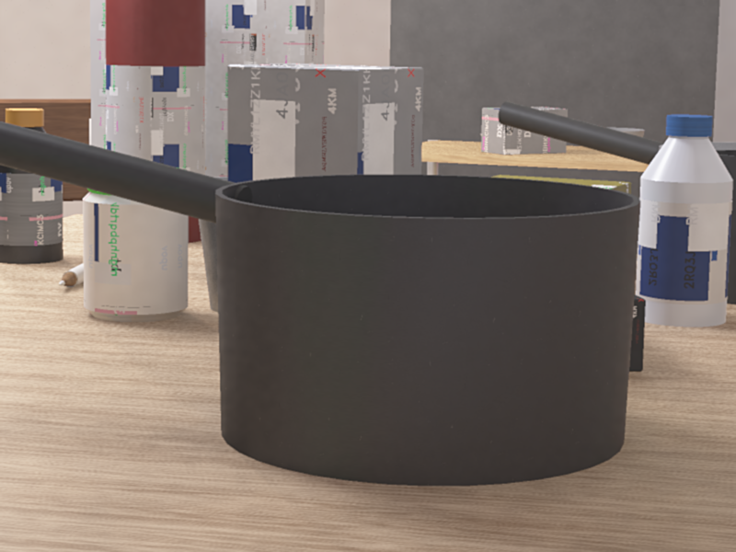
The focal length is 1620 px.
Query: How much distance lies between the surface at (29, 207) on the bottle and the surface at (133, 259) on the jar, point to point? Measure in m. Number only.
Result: 0.278
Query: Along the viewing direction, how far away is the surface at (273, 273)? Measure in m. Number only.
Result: 0.702
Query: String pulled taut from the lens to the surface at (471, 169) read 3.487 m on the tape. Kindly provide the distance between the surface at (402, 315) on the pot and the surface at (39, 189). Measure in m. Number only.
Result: 0.677
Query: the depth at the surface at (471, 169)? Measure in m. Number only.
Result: 3.487
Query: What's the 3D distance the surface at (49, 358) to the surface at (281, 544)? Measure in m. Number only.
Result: 0.365
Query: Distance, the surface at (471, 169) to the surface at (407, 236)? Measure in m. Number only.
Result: 2.83
